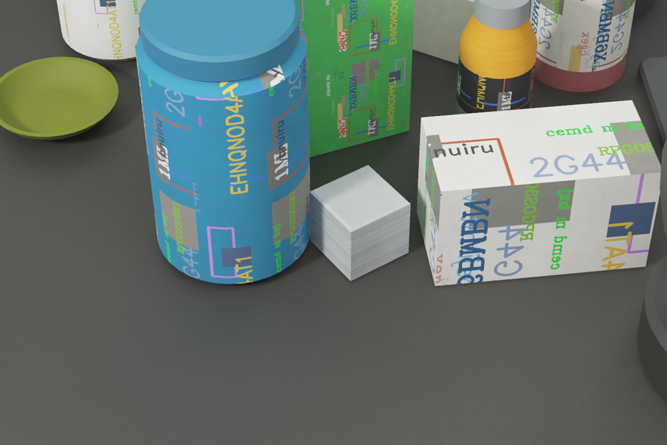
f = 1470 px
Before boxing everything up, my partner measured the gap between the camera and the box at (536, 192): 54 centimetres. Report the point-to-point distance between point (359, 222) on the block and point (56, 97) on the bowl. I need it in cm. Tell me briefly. Straight line: 17 centimetres.
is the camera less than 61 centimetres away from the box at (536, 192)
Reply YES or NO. YES.
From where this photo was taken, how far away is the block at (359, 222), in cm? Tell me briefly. Depth: 55 centimetres.
